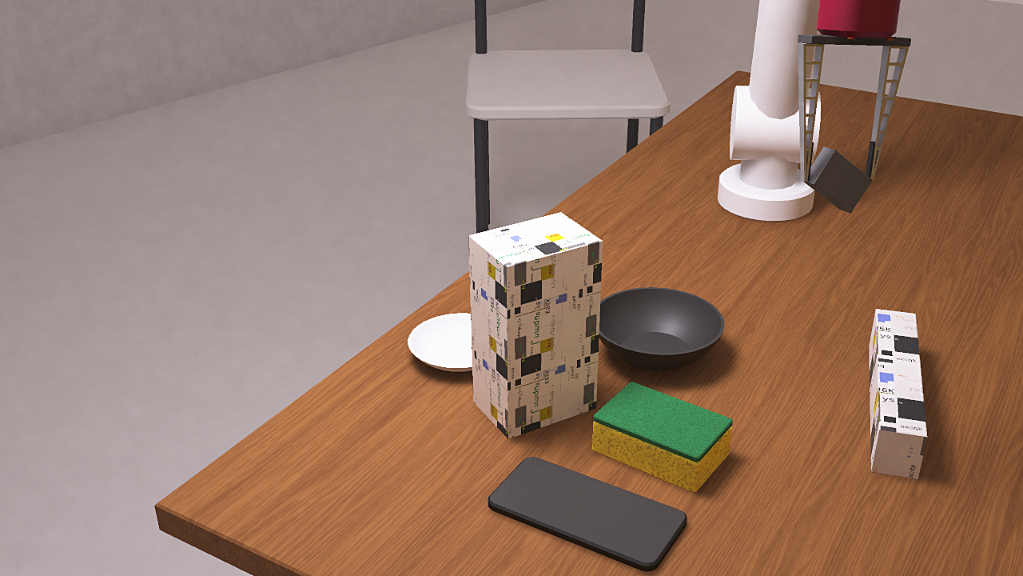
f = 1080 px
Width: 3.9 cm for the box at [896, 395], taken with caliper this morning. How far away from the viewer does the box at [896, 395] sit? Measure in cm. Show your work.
Actual size ≈ 3.9 cm (your figure)
Endpoints: (869, 394), (922, 393)
Size in the image = √((922 − 869)² + (394 − 393)²) = 53 px
Distance from the camera = focal length × actual size ÷ size in the image = 1080 × 3.9 ÷ 53 = 79.5 cm
